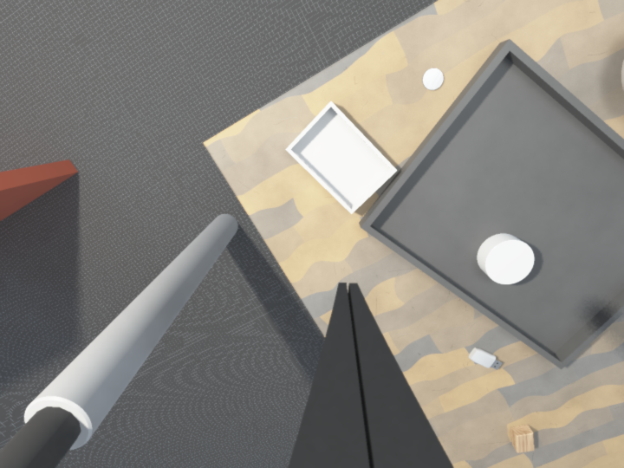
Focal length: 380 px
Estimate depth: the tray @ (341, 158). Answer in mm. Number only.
404
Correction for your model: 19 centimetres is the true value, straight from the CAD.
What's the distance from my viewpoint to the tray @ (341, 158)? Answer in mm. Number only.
190
